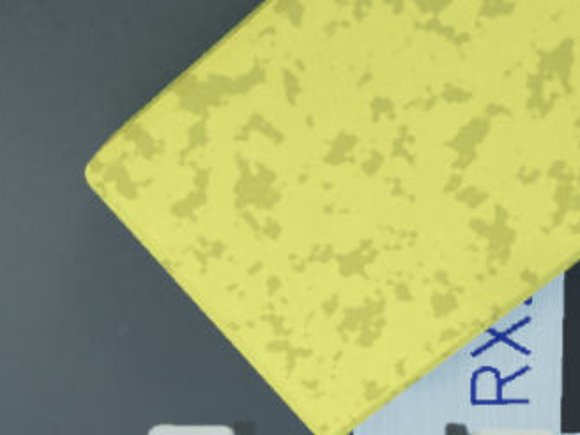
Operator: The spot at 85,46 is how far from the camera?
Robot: 21.1 centimetres
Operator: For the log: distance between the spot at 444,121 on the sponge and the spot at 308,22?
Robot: 2.4 centimetres
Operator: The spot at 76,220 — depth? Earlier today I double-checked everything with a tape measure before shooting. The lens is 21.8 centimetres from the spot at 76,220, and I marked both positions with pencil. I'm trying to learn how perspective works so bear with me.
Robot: 21.8 centimetres
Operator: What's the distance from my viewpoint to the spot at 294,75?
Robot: 18.1 centimetres
